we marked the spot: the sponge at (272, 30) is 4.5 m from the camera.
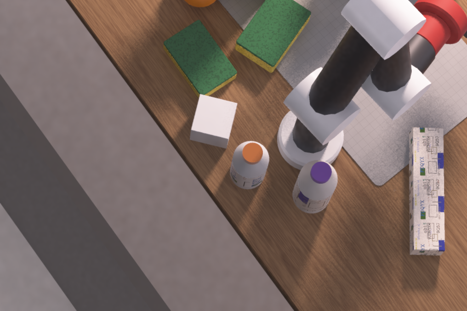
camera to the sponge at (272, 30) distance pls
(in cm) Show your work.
Distance = 450.0 cm (your figure)
No estimate is needed, so the answer is 450.0 cm.
